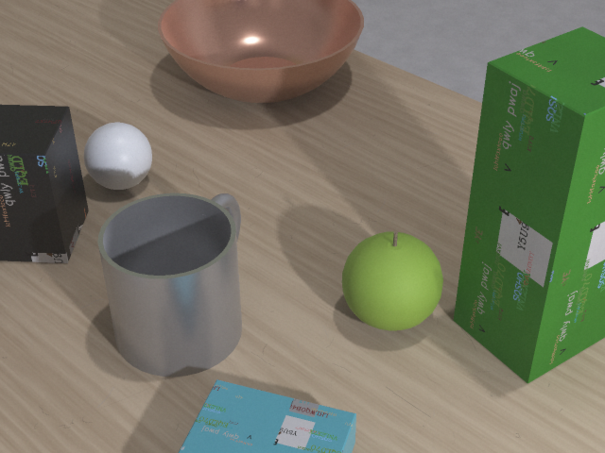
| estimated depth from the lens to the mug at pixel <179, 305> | 0.544 m |
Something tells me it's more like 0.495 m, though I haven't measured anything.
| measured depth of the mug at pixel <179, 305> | 0.544 m |
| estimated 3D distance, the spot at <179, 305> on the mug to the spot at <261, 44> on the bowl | 0.431 m |
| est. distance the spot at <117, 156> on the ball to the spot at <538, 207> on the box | 0.334 m |
